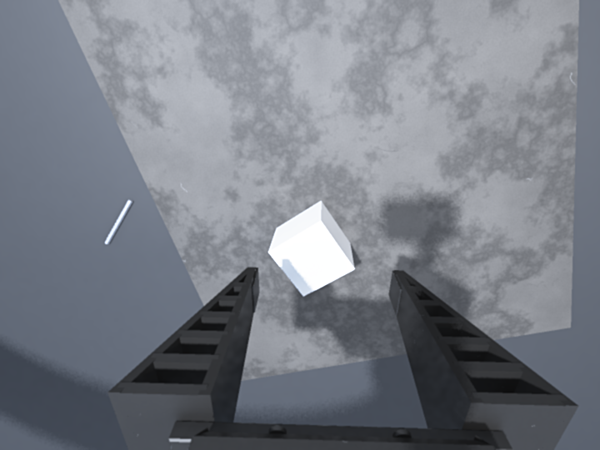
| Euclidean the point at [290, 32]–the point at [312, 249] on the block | 14.4 cm. |
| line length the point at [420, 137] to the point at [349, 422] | 30.4 cm. |
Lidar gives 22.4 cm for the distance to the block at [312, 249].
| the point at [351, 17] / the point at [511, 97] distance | 12 cm. |
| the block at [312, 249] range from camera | 22.4 cm. |
